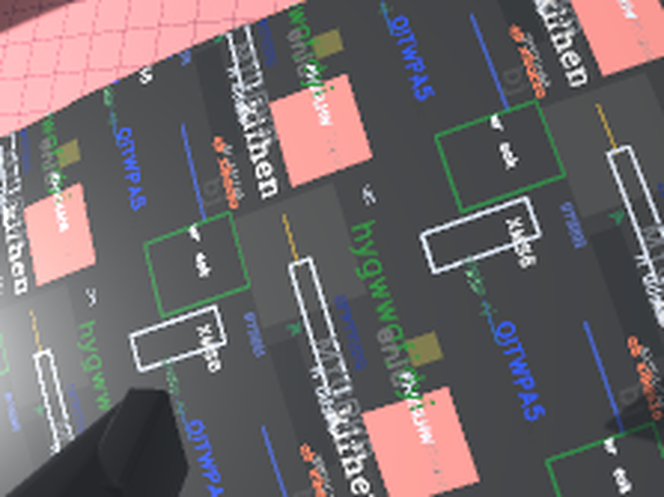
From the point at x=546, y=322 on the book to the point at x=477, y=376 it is 0.6 inches.
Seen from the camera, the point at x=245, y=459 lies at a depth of 5.1 inches.
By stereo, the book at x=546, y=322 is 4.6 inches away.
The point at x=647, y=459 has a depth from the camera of 4.3 inches.
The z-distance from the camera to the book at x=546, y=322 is 4.6 inches.
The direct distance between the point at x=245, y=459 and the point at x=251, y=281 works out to 1.3 inches.
